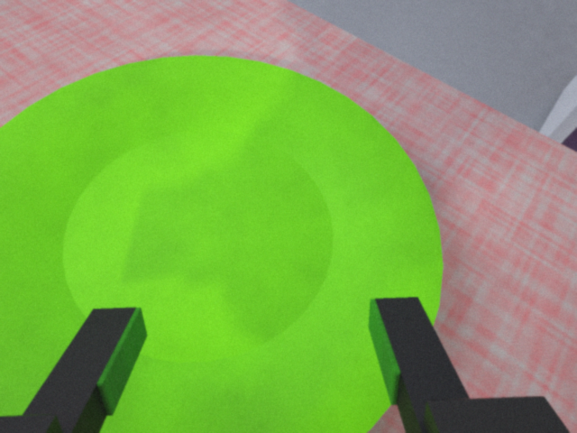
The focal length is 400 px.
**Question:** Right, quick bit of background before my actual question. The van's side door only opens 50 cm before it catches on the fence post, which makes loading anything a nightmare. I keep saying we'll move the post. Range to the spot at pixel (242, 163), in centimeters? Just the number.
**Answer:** 19

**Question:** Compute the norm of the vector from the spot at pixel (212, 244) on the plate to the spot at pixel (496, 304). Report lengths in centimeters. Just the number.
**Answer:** 12.1

